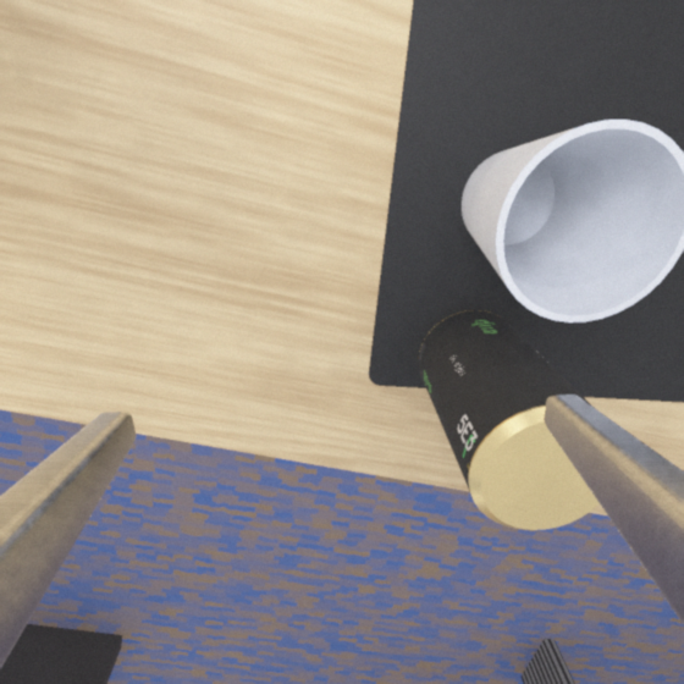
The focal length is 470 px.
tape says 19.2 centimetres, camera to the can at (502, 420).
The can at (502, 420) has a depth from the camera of 19.2 centimetres.
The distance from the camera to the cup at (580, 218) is 24.6 centimetres.
